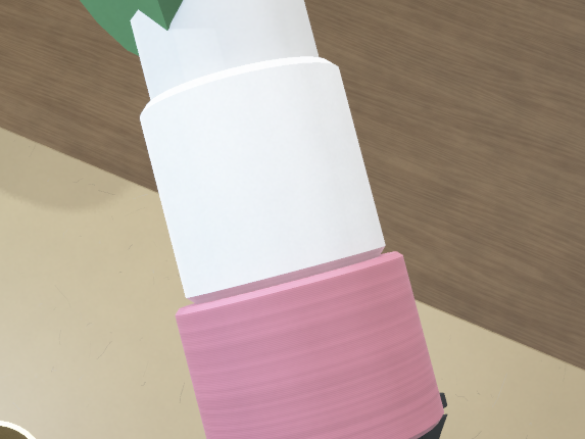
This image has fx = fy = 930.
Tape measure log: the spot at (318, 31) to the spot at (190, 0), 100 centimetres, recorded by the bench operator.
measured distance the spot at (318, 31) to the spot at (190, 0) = 100 centimetres
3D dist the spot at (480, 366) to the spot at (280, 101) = 34 centimetres
